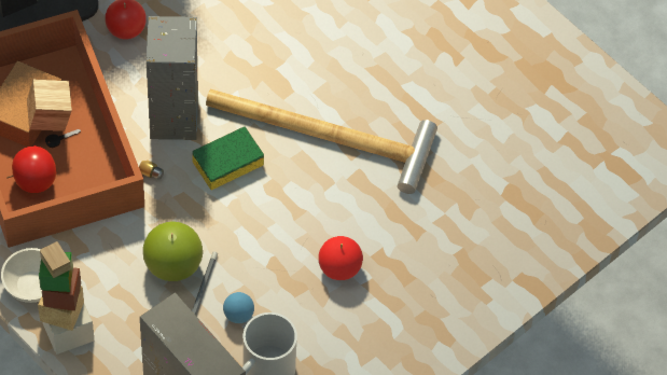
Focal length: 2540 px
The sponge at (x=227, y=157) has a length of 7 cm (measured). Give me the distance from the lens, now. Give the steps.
True size = 7.0 cm (from the question)
Opposite edges: (200, 171), (257, 143)
Size in the image = √((257 - 200)² + (171 - 143)²) = 64 px
Depth = focal length · true size / size in the image = 2540 · 7.0 / 64 = 277.8 cm
